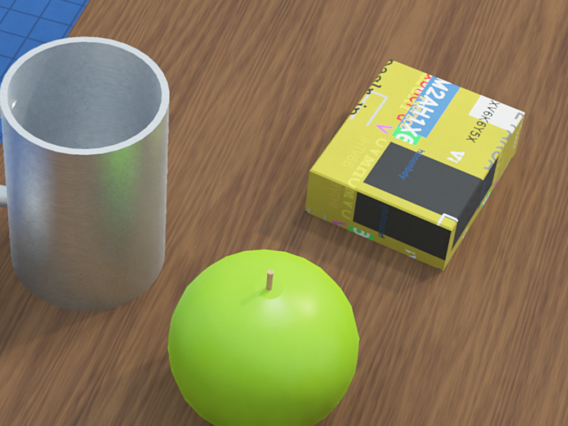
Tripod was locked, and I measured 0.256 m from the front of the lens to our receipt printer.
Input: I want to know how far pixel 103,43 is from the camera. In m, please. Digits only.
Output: 0.751
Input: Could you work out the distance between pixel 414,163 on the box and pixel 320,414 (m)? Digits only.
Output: 0.152
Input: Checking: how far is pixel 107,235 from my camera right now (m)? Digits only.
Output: 0.745
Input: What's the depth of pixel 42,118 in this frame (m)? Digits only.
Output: 0.774
